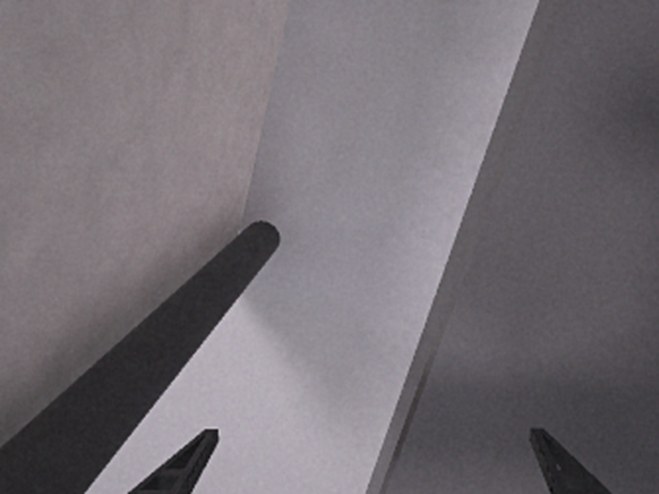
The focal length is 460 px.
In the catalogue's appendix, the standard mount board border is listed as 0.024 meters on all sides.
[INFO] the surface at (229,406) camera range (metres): 1.38
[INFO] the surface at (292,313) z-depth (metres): 1.252
